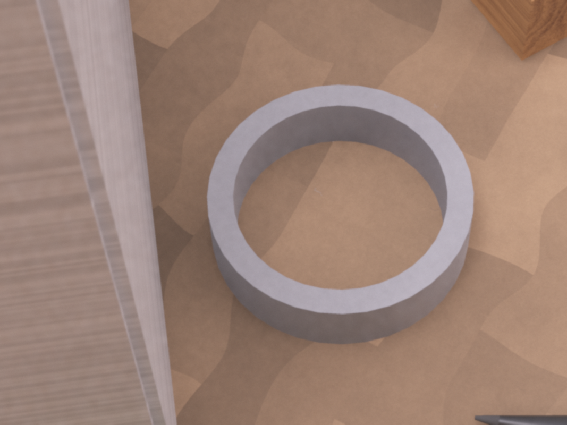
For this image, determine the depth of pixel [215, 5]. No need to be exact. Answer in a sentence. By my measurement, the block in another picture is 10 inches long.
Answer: The depth is 25 inches.
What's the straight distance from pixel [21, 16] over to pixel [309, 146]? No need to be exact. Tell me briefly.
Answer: Close to 12 inches.
